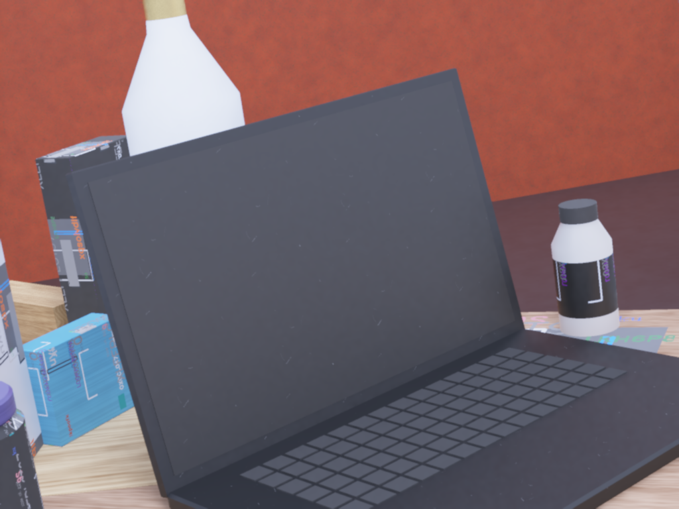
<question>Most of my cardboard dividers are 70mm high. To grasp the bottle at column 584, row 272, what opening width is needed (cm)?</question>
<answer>4.7</answer>
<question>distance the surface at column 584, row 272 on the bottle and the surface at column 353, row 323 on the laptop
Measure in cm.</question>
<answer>20.5</answer>
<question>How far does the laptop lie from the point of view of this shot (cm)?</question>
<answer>98</answer>
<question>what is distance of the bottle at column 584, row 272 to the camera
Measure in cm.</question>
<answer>106.9</answer>
